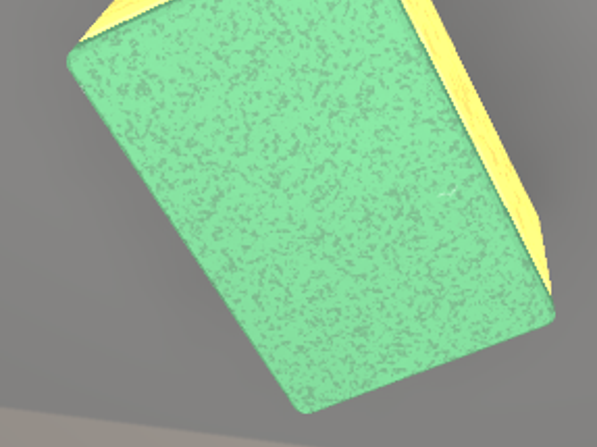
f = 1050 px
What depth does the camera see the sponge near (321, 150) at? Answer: 0.186 metres.
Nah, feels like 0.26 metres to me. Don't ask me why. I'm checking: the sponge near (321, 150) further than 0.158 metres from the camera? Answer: Yep.
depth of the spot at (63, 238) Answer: 0.247 metres.
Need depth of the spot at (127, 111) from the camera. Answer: 0.186 metres.
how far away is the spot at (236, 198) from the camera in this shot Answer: 0.193 metres.
